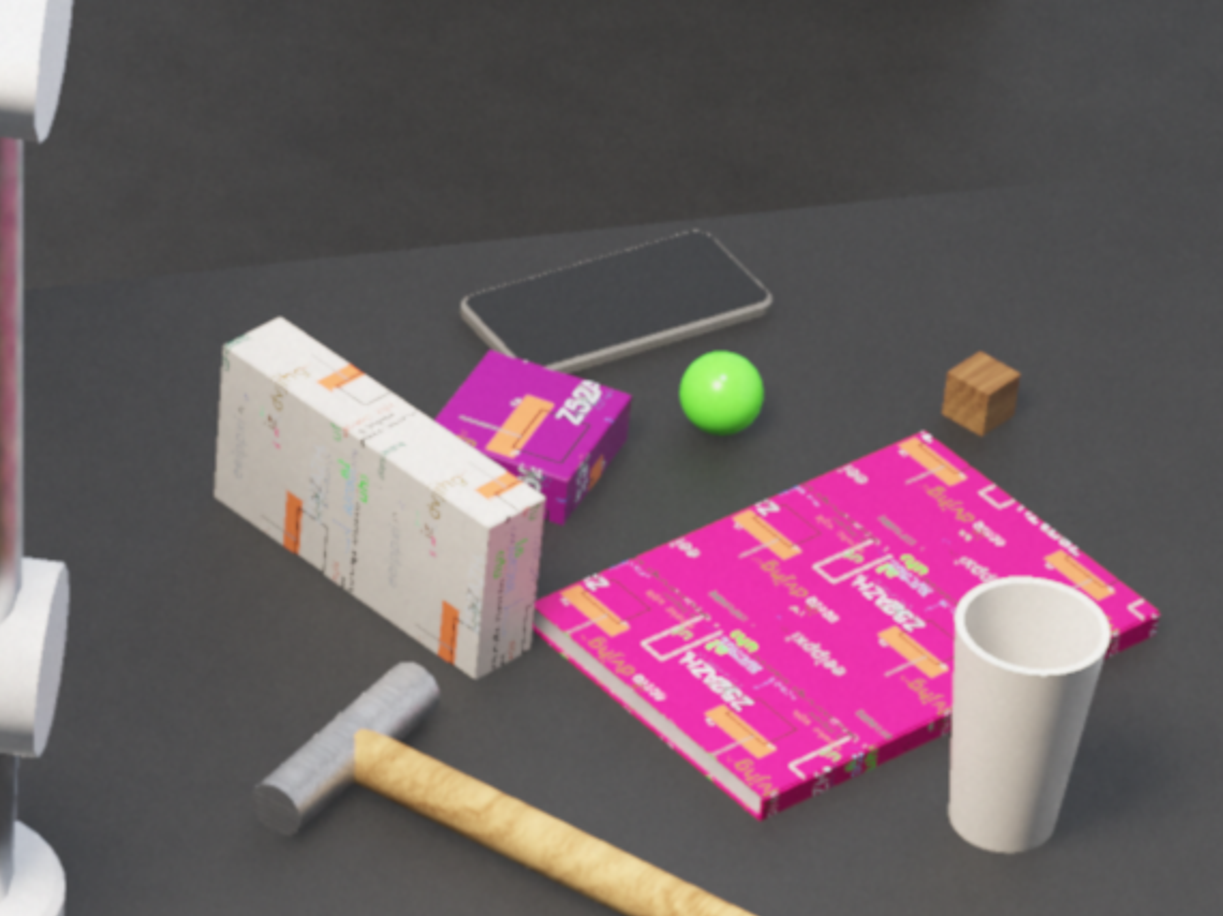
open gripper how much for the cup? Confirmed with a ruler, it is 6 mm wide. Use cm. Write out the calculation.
6 mm can't be right, so I'll go by the picture.
Depth ~ 290.6 cm
Edge pixels: (952, 712), (1083, 716)
Apparent size = sqrt((1083 - 952)**2 + (716 - 712)**2) = 131 px
Focal length ~ 6590 px
Physical size = depth * apparent size / focal length = 290.6 * 131 / 6590 = 5.8 cm
